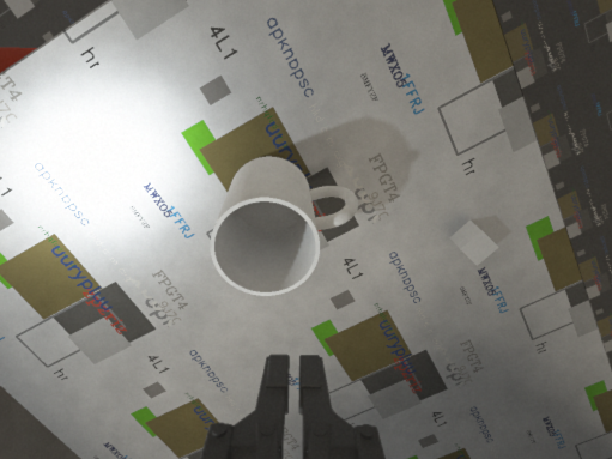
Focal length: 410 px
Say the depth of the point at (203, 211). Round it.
40 cm.

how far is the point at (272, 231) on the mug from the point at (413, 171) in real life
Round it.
15 cm.

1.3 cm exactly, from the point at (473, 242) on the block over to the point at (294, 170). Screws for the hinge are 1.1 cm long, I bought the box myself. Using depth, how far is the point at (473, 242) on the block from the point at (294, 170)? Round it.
It looks closer to 19 cm, so I'd double-check that 1.3 cm.

